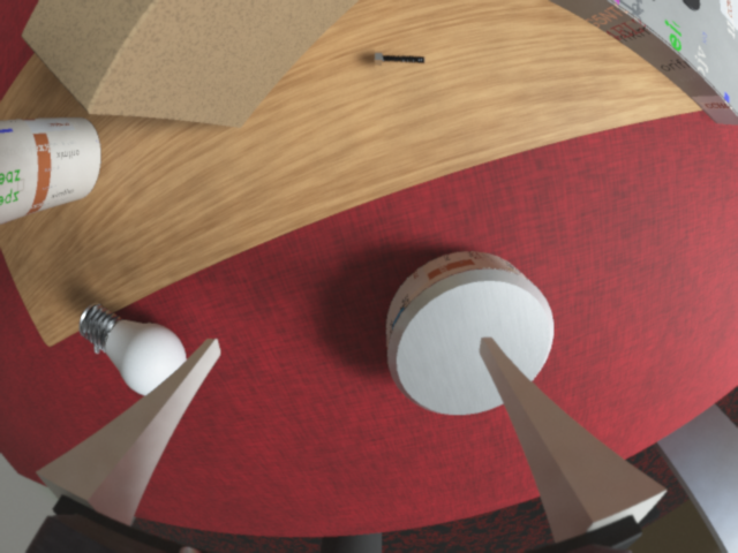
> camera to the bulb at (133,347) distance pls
About 148 mm
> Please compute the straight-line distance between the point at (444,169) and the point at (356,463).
About 215 mm
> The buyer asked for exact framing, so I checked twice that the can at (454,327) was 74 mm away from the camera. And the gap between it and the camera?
74 mm
